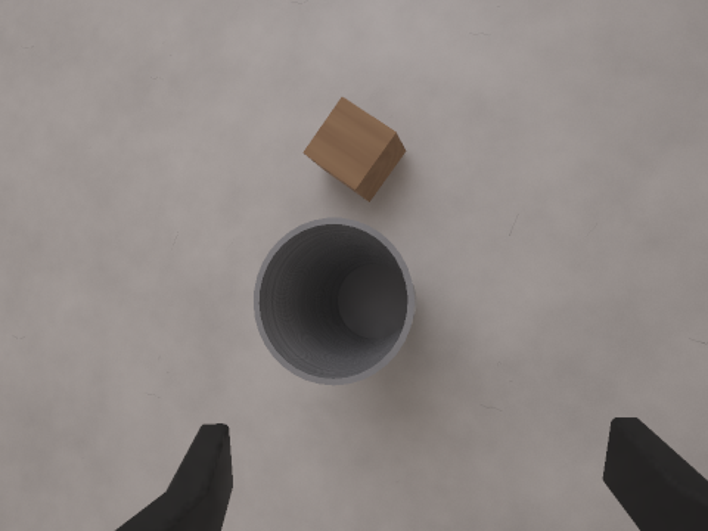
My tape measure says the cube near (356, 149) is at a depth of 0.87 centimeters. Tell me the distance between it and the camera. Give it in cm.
About 31.5 centimeters, going by the photo. Is 0.87 centimeters a typo?

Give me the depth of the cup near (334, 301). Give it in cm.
Approx. 34.4 centimeters

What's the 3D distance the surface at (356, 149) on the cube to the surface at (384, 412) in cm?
Approx. 16.5 centimeters

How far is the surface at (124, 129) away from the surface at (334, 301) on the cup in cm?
Approx. 21.4 centimeters

